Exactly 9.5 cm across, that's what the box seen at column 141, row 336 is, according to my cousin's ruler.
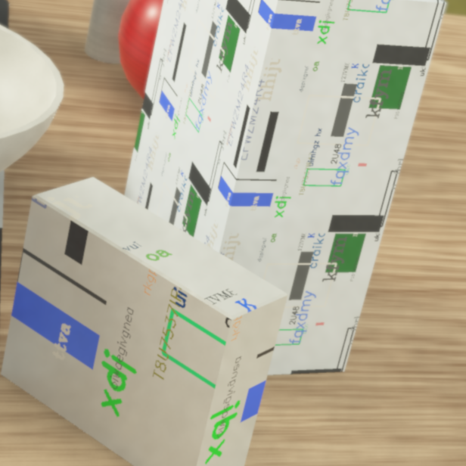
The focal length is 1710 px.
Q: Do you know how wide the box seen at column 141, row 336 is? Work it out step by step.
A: Real span = 9.5 cm (as stated)
So the width is 9.5 cm.
